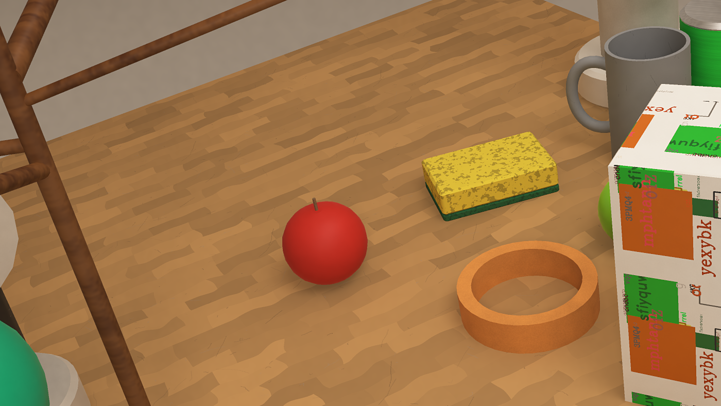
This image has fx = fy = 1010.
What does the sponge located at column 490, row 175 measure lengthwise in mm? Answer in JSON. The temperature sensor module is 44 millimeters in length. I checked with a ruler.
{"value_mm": 104}

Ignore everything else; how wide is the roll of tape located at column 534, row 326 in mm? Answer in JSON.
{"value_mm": 93}

